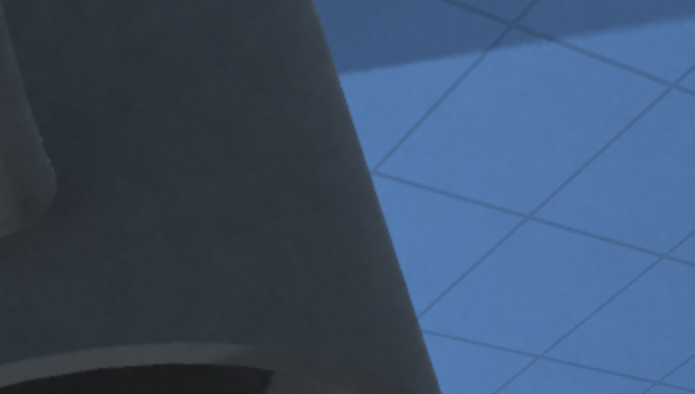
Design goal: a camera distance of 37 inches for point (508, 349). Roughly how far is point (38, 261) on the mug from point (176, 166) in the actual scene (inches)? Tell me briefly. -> Straight line: 0.6 inches.
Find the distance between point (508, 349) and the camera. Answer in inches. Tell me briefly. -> I'd say 12.2 inches.
